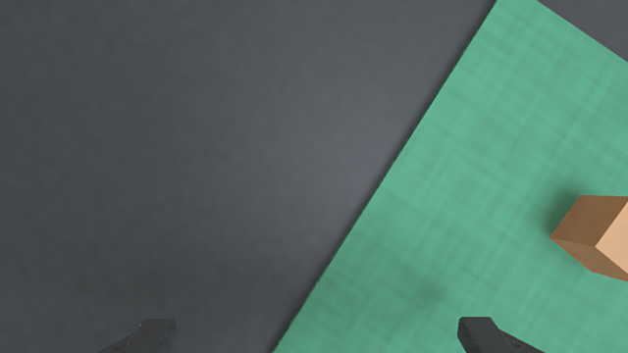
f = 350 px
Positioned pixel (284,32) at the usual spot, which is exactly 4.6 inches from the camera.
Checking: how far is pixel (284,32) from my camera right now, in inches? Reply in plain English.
The camera is 4.6 inches from pixel (284,32).

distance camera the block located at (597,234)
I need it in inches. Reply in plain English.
That's 4 inches.

